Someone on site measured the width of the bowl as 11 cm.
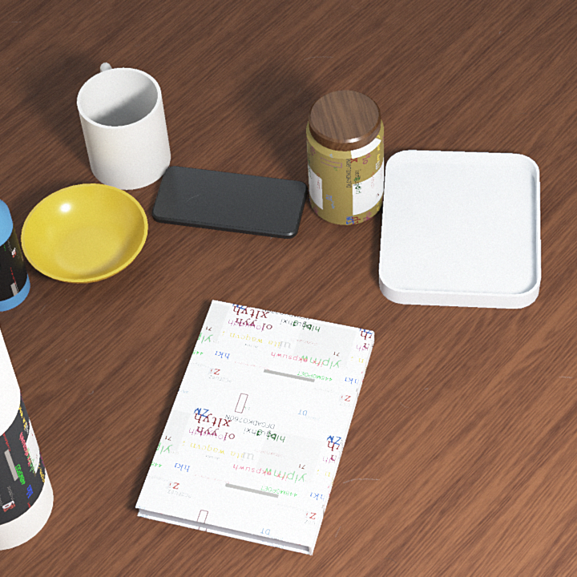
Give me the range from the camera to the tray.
It's 137 cm away.
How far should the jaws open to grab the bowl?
11 cm
